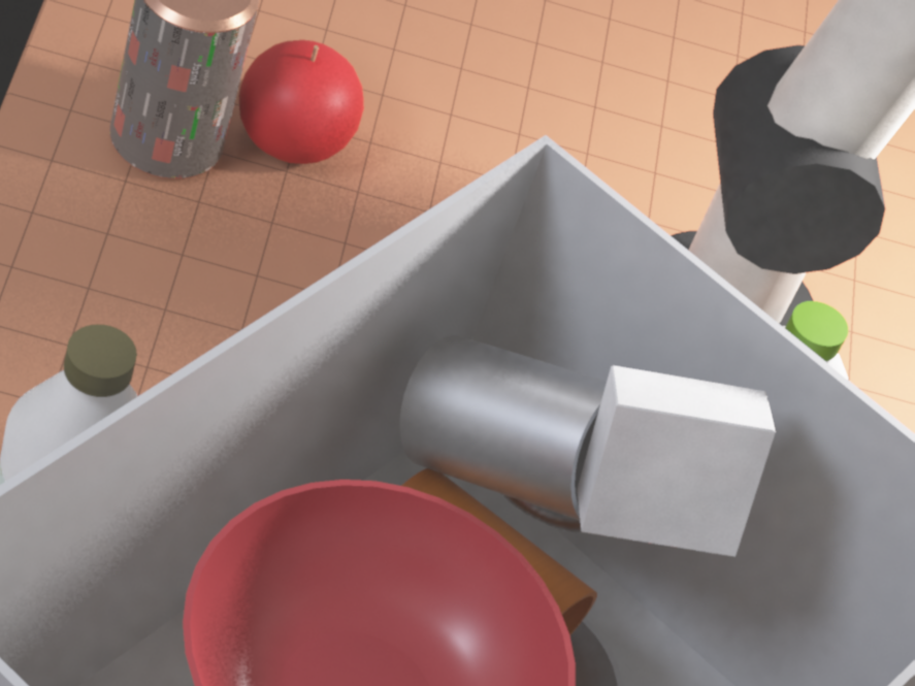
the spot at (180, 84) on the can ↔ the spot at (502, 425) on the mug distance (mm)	323
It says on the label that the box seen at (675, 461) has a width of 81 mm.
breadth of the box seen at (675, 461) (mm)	81
